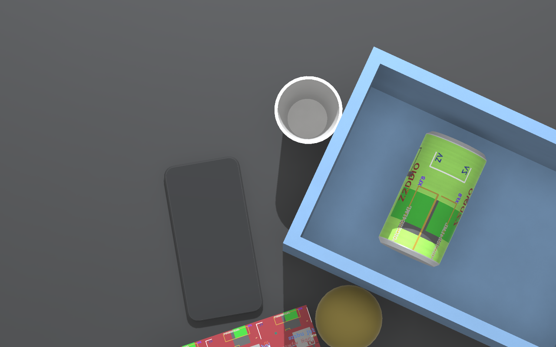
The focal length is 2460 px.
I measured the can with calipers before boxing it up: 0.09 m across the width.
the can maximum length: 0.17 m
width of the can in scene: 0.09 m
